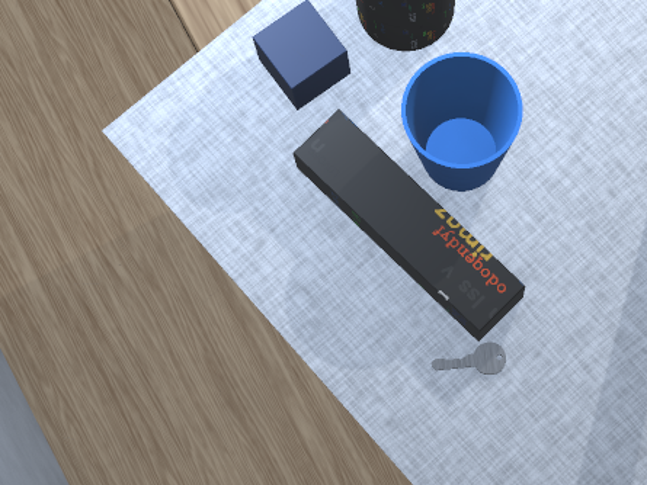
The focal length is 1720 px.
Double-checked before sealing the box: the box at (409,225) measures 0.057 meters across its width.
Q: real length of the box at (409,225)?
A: 0.217 meters.
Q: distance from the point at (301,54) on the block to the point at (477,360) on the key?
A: 0.291 meters
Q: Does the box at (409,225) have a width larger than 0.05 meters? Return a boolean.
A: True
